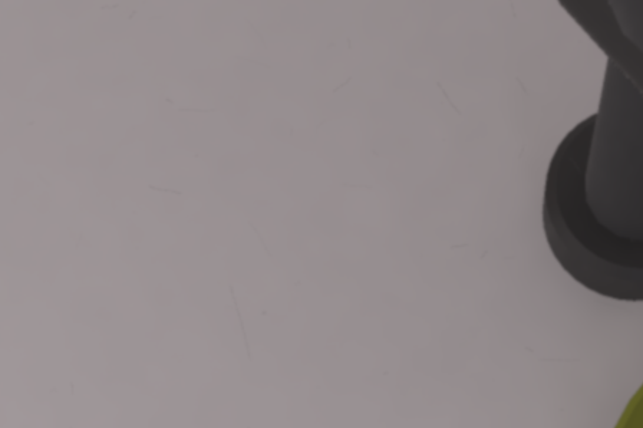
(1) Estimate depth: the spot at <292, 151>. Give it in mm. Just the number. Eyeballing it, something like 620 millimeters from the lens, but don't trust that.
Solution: 739
